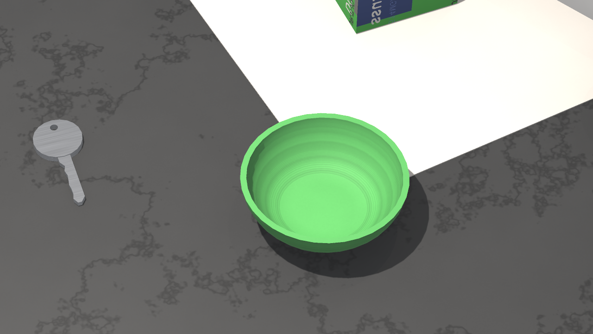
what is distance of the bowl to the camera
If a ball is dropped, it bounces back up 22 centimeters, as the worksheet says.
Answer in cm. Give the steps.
Physical size ≈ 8.1 cm
Opposite edges: (241, 183), (408, 183)
Size in the image = 408 − 241 = 167 px
Focal length ≈ 1940 px
Distance = focal length × physical size / size in the image = 1940 × 8.1 / 167 = 94.1 cm
